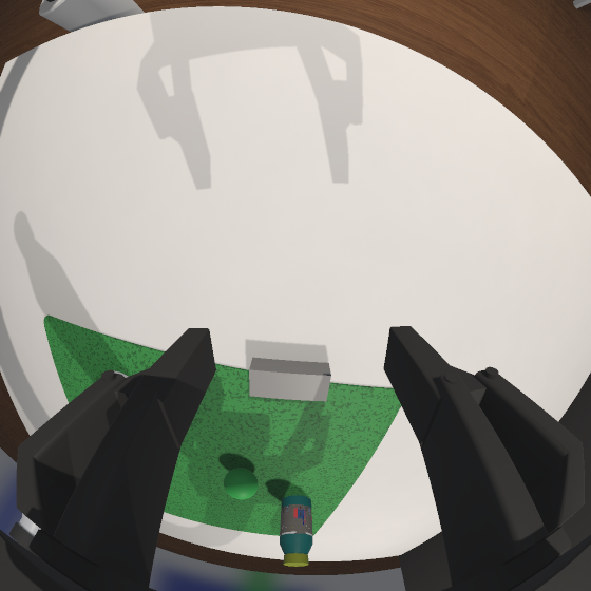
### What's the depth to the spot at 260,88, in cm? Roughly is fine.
The scene depth at the spot at 260,88 is 14 cm.

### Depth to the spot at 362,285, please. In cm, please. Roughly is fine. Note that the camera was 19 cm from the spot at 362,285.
The distance from the camera to the spot at 362,285 is 19 cm.

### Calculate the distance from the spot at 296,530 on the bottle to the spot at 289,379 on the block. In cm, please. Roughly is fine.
In the real scene, the spot at 296,530 on the bottle and the spot at 289,379 on the block are separated by 24 cm, point to point.

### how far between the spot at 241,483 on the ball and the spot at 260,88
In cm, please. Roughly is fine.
The direct distance between the spot at 241,483 on the ball and the spot at 260,88 works out to 37 cm.

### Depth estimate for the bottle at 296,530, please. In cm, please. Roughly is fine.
Seen from the camera, the bottle at 296,530 lies at a depth of 24 cm.

